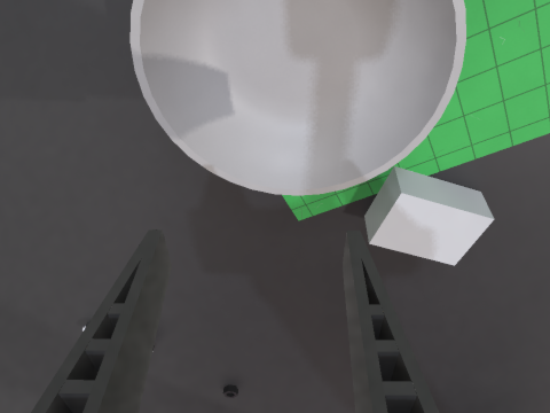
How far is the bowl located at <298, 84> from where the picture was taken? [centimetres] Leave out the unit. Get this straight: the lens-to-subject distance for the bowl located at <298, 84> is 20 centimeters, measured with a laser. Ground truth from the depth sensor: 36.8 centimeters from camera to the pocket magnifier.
20

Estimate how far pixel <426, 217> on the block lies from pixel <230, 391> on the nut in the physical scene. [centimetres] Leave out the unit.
24.8

